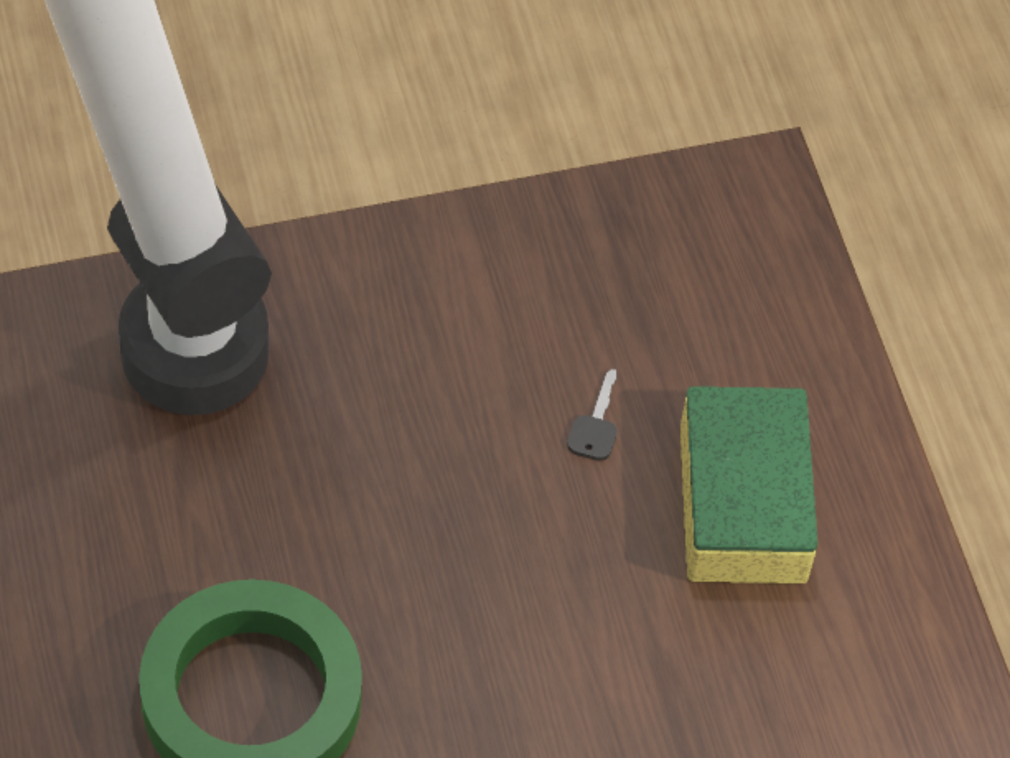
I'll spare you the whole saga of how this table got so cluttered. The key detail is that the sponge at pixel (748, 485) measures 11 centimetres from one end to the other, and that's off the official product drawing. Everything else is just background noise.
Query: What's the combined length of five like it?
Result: 55 centimetres
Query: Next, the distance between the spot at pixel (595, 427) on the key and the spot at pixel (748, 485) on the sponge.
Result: 11 centimetres
